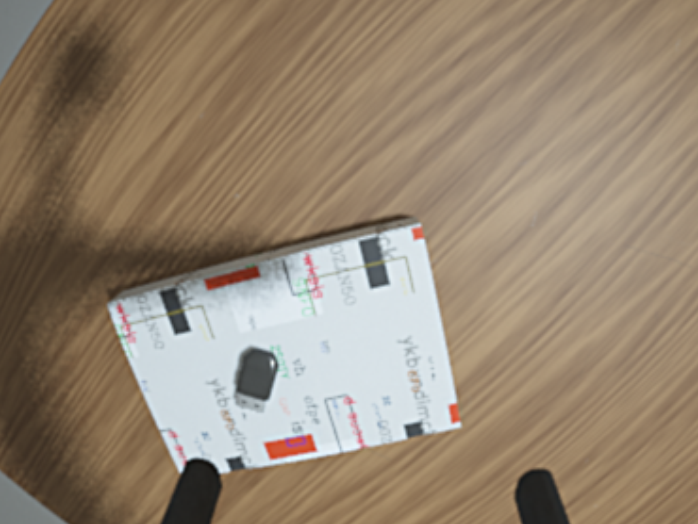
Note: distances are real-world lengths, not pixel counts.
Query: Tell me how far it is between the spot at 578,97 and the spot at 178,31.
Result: It comes to 226 mm.
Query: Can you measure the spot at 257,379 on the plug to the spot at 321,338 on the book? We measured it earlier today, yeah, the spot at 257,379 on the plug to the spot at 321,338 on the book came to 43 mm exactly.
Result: 43 mm
